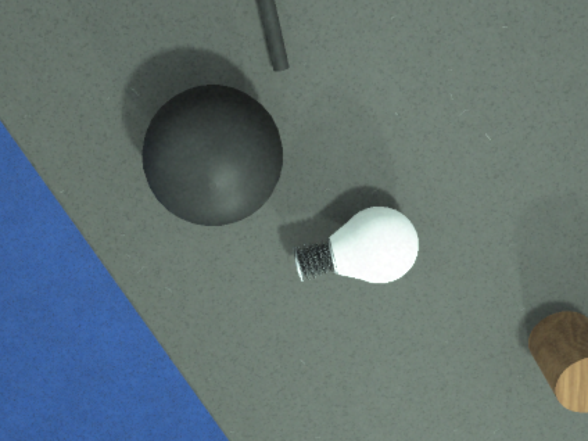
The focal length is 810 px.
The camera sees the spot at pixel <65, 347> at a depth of 57.3in.
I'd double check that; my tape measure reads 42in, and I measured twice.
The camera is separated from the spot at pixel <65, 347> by 42in.
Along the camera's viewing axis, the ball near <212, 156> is 8.6in out.
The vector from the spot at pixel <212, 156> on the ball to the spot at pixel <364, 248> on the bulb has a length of 2.5in.
